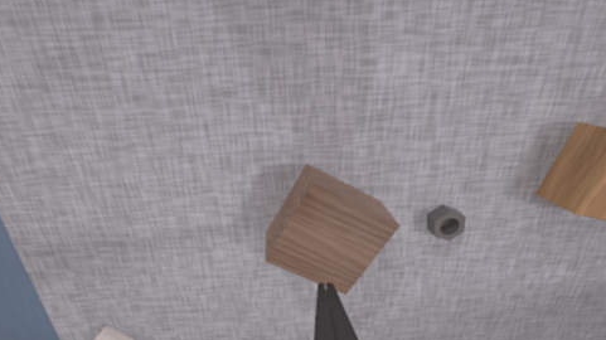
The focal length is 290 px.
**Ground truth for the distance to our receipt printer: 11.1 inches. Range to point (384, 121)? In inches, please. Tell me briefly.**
Estimated at 5.7 inches.

